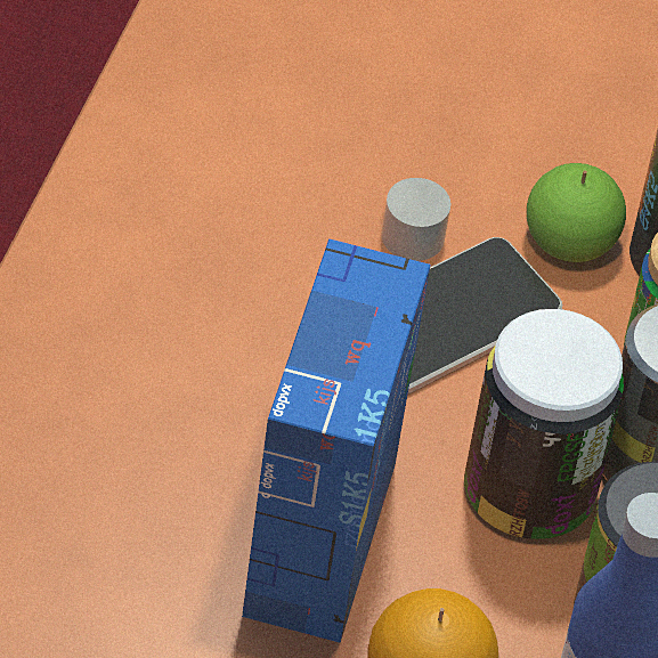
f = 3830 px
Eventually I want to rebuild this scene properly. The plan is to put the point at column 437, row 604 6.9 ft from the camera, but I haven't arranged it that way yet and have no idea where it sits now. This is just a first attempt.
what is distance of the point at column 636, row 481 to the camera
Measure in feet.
7.2 ft
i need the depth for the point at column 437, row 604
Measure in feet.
7.2 ft
